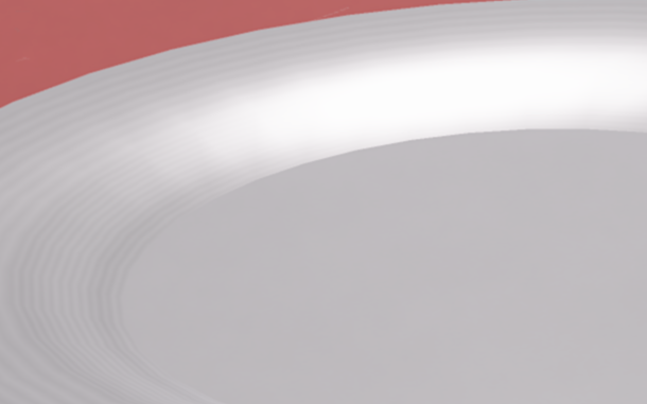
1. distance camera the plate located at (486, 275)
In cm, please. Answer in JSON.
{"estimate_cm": 31}
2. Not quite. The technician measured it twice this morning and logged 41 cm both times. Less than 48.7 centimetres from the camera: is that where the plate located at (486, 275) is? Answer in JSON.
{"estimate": true}
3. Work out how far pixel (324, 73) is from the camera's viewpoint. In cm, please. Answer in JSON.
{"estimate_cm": 50.4}
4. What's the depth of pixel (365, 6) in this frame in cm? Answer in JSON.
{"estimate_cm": 60.6}
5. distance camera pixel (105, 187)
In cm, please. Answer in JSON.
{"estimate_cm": 45.4}
